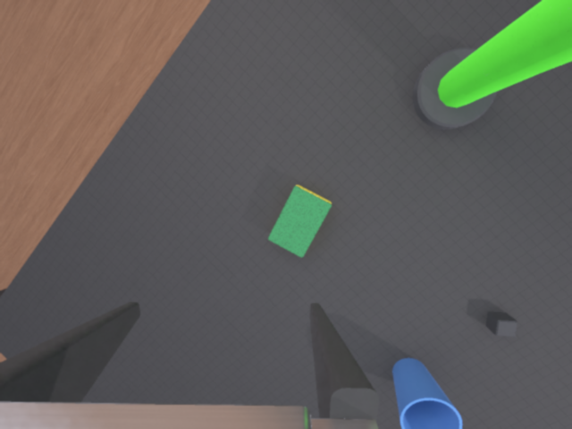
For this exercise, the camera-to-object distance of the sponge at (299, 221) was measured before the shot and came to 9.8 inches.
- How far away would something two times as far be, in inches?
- That comes to 19.6 inches.
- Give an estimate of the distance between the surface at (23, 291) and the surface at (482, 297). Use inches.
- 23.1 inches
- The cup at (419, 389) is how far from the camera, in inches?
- 9.1 inches from the camera.
